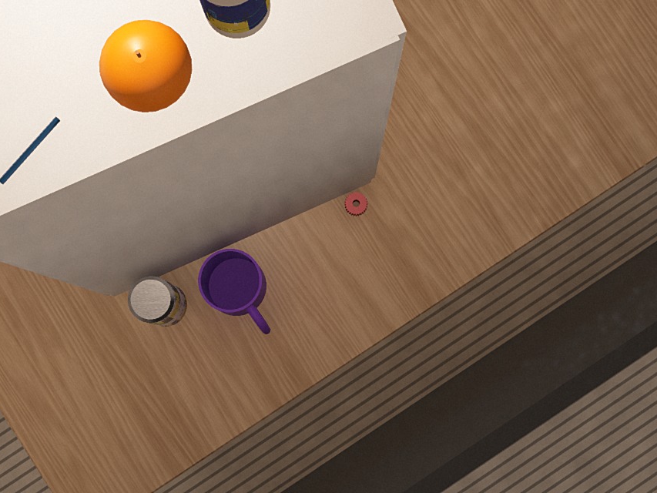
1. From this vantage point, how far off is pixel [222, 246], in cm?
~157.2 centimetres
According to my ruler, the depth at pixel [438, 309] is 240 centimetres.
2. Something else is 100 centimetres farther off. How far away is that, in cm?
340 centimetres
